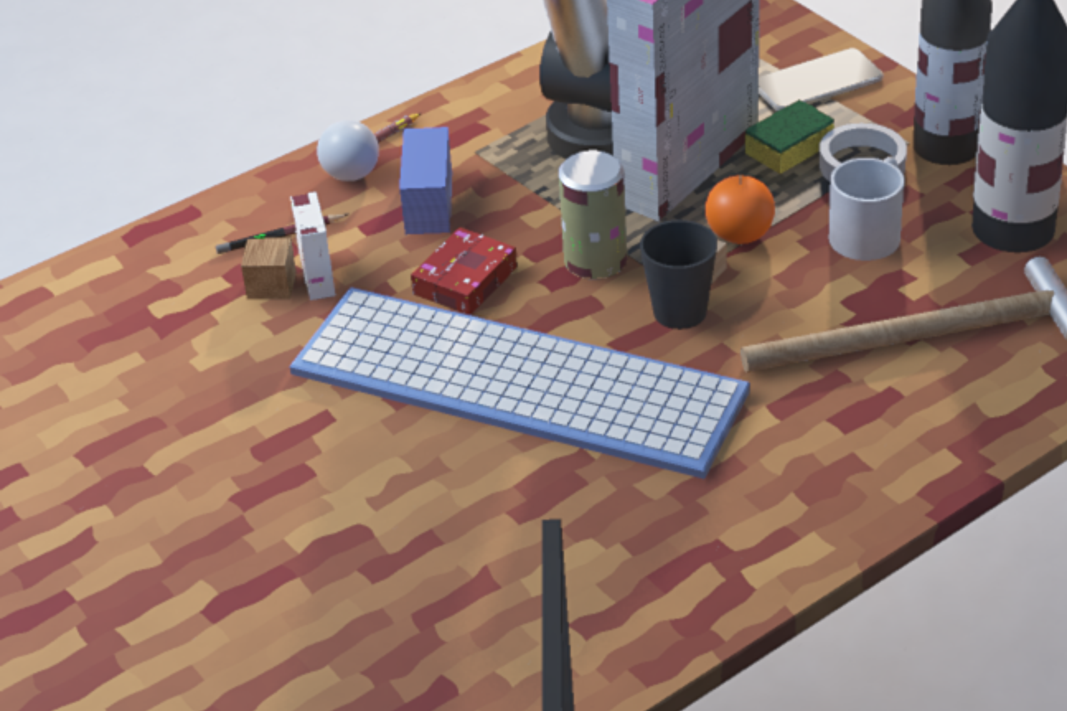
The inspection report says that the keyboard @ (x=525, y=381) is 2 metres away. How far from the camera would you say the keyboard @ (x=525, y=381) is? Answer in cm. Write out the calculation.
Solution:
Depth = 200.0 cm (your figure)
Answer: 200.0 cm
